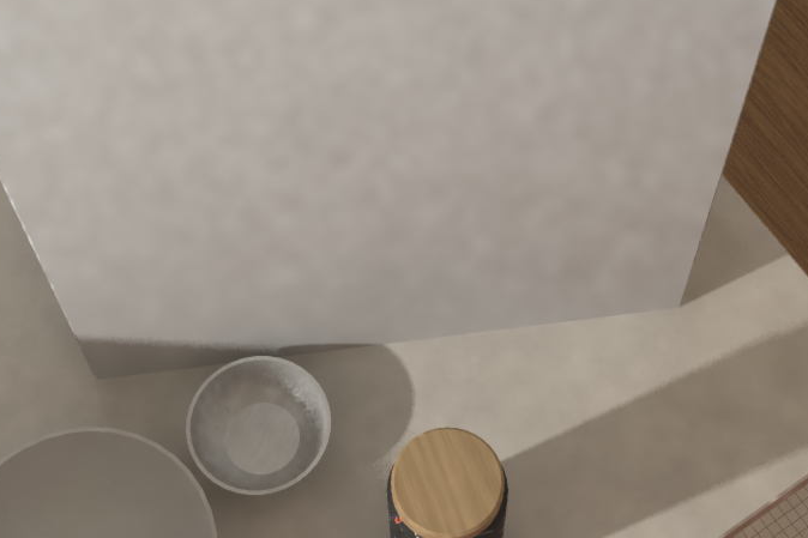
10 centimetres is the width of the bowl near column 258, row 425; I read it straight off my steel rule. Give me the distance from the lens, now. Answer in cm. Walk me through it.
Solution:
True size ≈ 10.0 cm, as given
Endpoints: (186, 425), (330, 425)
Size in the image = 330 − 186 = 144 px
Focal length ≈ 1710 px
Distance = focal length × true size ÷ size in the image = 1710 × 10.0 ÷ 144 = 118.8 cm
